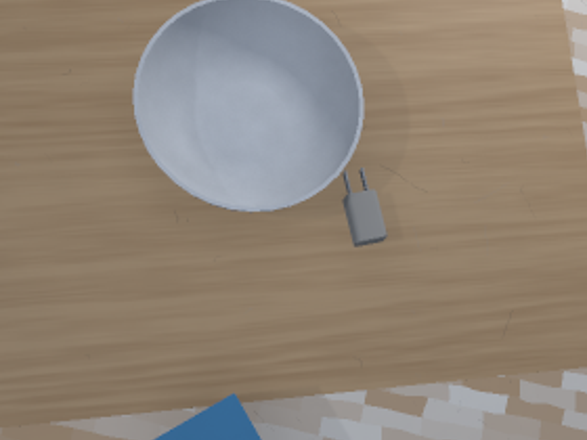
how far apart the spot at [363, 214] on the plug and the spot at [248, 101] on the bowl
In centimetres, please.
11.9 cm

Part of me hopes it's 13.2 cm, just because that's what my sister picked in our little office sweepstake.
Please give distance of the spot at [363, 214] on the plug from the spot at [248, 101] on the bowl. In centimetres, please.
11.9 cm

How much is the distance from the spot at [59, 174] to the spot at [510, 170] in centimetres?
33.1 cm

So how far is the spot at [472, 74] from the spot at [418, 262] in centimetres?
15.8 cm

